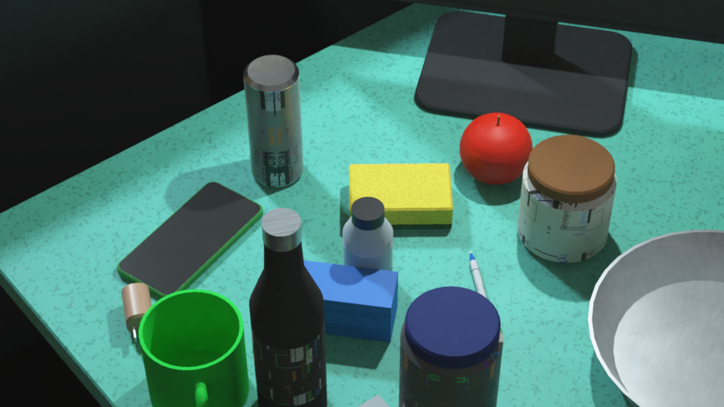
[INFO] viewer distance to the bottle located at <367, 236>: 1268 millimeters
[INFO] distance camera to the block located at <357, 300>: 1259 millimeters
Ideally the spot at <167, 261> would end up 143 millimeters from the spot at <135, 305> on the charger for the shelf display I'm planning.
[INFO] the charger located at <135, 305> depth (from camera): 1284 millimeters
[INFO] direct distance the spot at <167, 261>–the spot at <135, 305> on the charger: 75 millimeters
